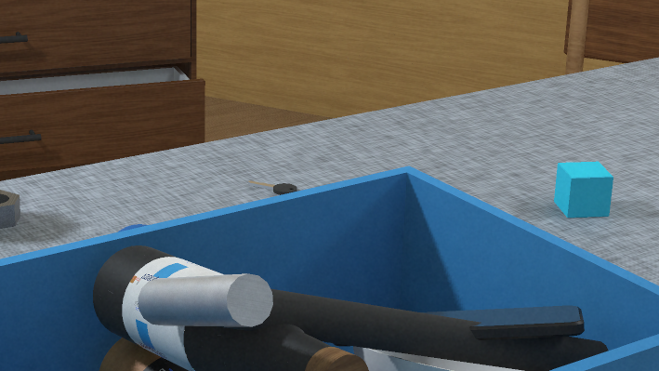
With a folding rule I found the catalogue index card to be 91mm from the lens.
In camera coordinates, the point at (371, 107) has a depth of 4123mm.
